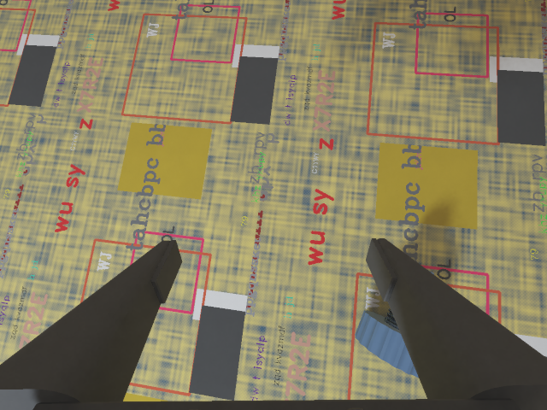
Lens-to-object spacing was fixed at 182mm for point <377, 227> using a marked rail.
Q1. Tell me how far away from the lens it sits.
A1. 182mm.

